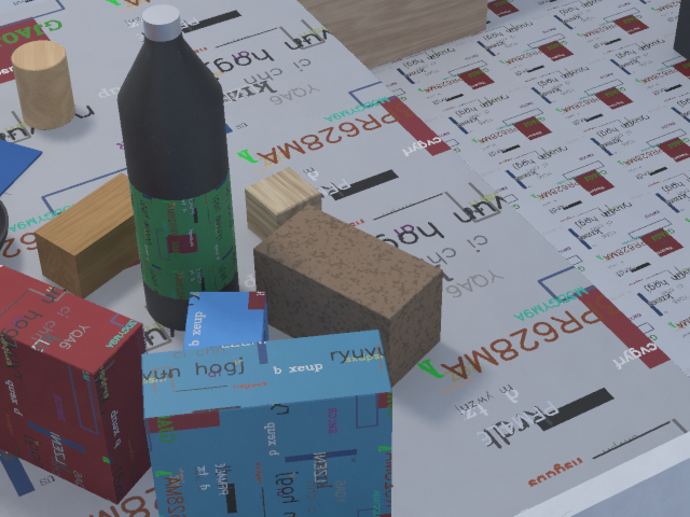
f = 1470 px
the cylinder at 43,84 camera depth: 154.2 centimetres
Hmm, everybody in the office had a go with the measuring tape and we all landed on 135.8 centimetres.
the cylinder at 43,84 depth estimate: 135.8 centimetres
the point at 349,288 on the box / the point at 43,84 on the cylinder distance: 42.1 centimetres
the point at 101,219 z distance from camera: 121.6 centimetres
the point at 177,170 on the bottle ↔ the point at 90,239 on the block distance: 15.6 centimetres
